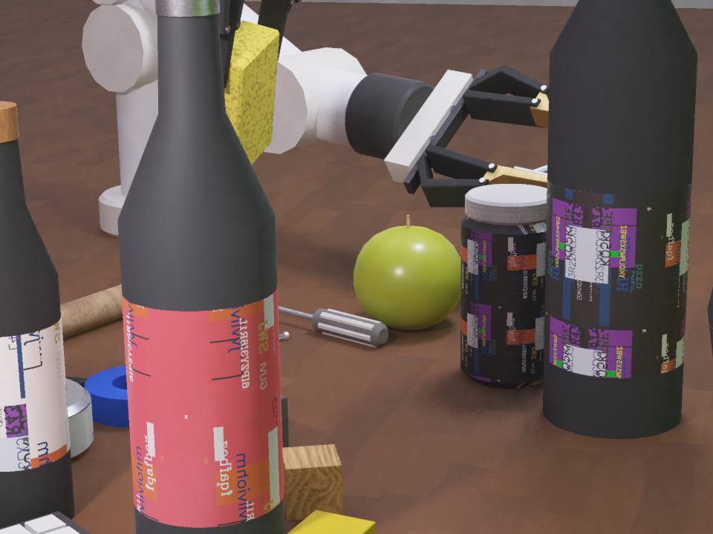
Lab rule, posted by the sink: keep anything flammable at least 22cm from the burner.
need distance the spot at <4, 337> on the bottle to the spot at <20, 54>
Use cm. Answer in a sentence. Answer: The spot at <4, 337> on the bottle and the spot at <20, 54> are 196.3 cm apart.
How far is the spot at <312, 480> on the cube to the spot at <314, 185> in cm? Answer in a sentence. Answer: Taking depth into account, the spot at <312, 480> on the cube and the spot at <314, 185> are 83.5 cm apart.
